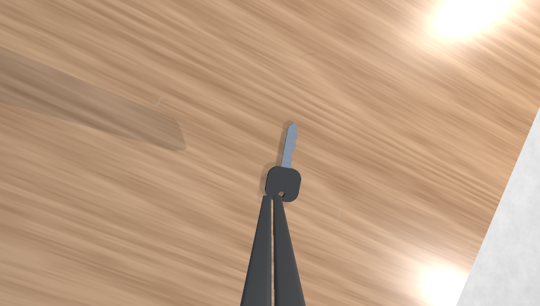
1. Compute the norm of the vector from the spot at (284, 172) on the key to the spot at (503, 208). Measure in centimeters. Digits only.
142.9
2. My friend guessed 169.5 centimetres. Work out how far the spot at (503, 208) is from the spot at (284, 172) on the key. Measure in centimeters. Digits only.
142.9
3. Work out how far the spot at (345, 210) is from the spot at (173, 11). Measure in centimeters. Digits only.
17
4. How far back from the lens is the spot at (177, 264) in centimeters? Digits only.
16.3
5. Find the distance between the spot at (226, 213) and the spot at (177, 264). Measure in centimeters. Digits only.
4.4
